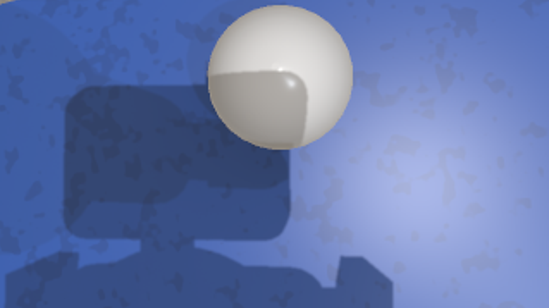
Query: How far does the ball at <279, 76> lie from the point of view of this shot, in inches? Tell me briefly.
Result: Roughly 7.3 inches from the viewpoint.
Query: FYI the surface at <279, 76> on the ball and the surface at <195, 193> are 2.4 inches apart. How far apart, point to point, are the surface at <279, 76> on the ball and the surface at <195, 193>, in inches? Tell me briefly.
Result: Based on your figure, 2.4 inches.
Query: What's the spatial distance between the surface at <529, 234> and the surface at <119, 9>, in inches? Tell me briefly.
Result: I get 5.9 inches.
